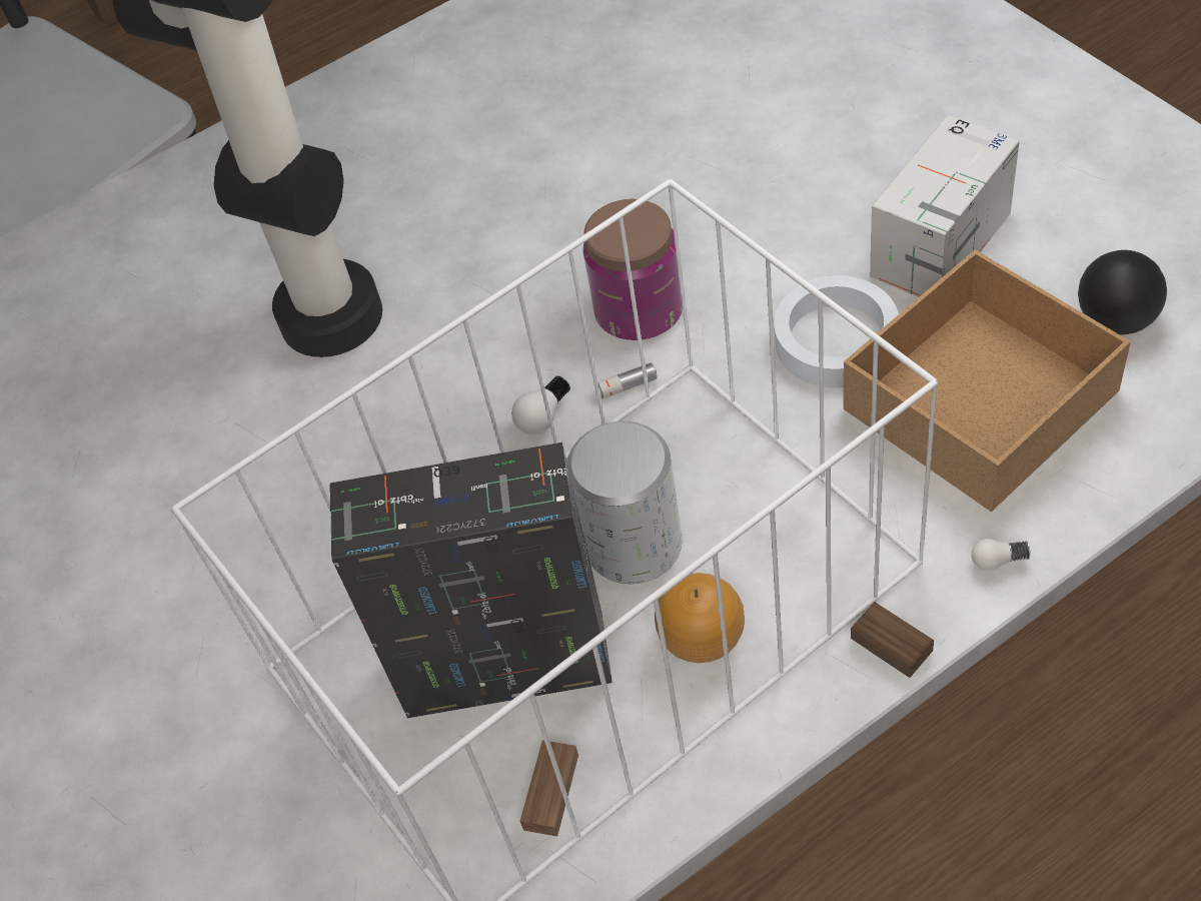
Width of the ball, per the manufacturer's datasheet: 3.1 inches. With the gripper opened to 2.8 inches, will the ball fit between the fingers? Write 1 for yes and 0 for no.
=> 0
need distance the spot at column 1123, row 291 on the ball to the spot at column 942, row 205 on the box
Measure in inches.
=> 7.4 inches
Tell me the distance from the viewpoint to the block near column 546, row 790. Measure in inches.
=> 50.1 inches
